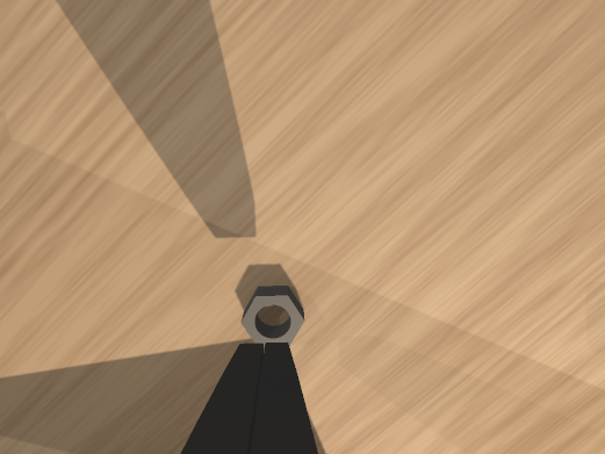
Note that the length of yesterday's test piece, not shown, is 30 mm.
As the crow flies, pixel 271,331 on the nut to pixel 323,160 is 64 mm.
